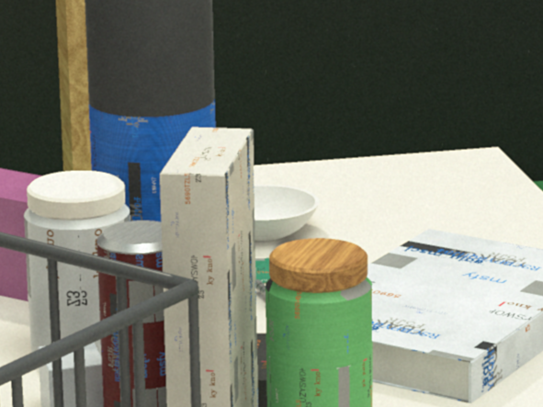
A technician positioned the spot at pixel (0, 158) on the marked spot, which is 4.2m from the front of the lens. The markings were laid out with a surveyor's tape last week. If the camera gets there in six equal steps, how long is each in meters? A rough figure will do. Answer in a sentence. Going by the figure you gave, it's 0.7m.
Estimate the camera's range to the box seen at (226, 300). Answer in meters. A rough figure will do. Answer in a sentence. That's 1.4m.
